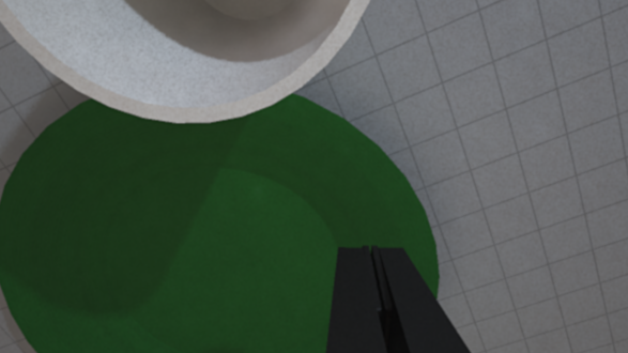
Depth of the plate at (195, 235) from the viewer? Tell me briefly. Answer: The scene depth at the plate at (195, 235) is 194 millimetres.
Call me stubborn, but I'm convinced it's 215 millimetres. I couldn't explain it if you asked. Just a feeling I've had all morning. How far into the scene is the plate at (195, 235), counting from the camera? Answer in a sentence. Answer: The range from the camera to the plate at (195, 235) is 194 millimetres.
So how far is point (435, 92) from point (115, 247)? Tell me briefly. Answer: The straight-line distance between point (435, 92) and point (115, 247) is 156 millimetres.
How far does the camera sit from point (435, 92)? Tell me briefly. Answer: Along the camera's viewing axis, point (435, 92) is 172 millimetres out.
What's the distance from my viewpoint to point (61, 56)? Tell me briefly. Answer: The z-distance from the camera to point (61, 56) is 79 millimetres.
